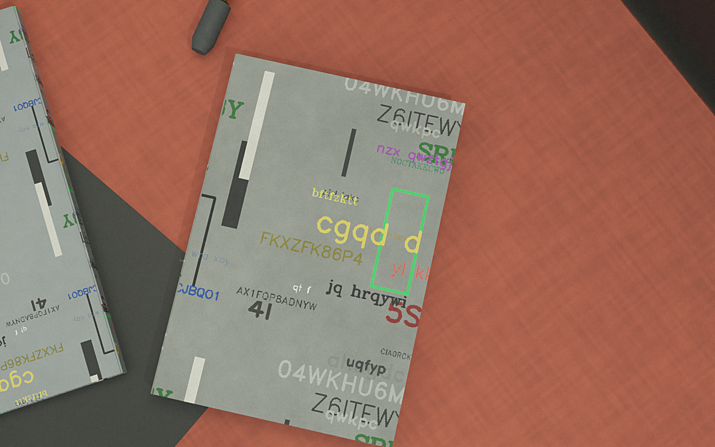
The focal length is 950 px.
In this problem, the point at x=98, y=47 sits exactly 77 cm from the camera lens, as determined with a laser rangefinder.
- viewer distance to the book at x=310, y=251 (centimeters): 72.4
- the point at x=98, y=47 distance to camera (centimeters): 77
